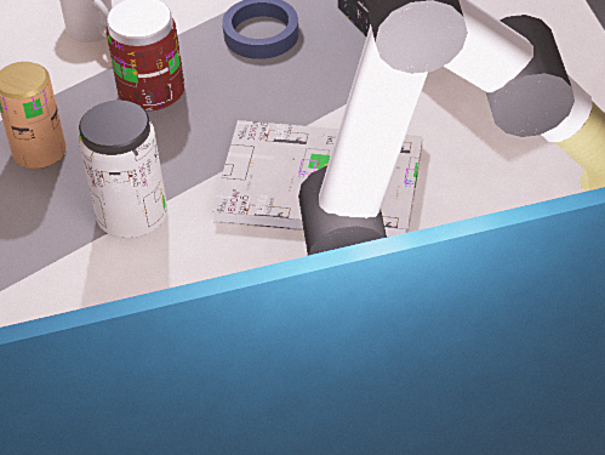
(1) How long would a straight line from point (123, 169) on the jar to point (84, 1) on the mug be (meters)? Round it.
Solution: 0.4
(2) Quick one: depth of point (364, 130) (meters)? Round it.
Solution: 1.4
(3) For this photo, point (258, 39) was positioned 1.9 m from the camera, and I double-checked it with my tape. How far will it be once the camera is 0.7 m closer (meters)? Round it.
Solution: 1.2
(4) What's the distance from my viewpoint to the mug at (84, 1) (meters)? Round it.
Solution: 1.9
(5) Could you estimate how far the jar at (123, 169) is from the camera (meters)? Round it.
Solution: 1.6
